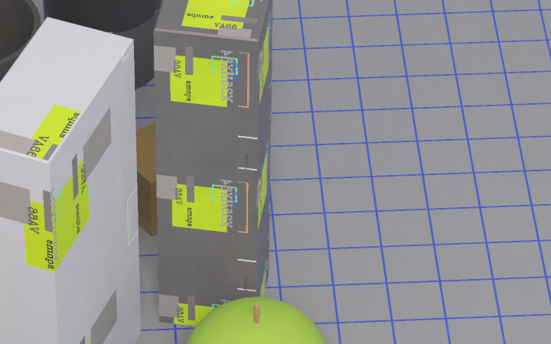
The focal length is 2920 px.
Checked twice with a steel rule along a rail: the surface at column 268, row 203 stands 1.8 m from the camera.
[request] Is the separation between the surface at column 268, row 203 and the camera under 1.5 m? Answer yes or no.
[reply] No
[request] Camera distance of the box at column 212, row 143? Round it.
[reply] That's 1.7 m.
